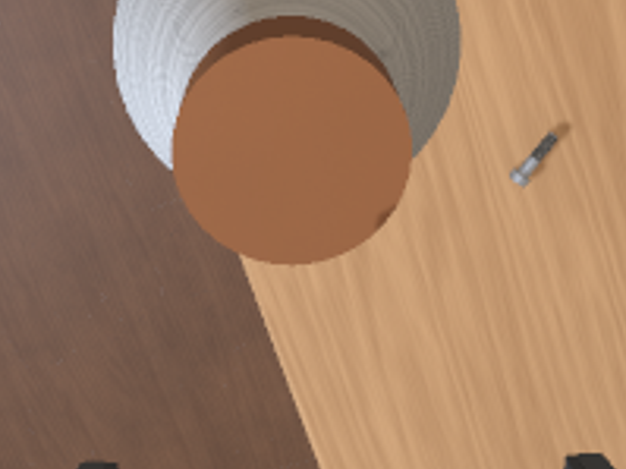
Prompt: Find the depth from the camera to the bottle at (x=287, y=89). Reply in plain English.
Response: The camera sees the bottle at (x=287, y=89) at a depth of 131 millimeters.

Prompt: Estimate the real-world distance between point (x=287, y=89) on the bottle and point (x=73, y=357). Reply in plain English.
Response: Measured in 3D, the distance from point (x=287, y=89) on the bottle to point (x=73, y=357) is 1181 millimeters.

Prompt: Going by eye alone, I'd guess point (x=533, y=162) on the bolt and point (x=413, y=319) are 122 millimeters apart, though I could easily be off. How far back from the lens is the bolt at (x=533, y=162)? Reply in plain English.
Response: The depth of the bolt at (x=533, y=162) is 332 millimeters.

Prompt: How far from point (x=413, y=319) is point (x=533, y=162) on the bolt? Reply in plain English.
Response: The segment joining point (x=533, y=162) on the bolt and point (x=413, y=319) has a length of 65 millimeters.

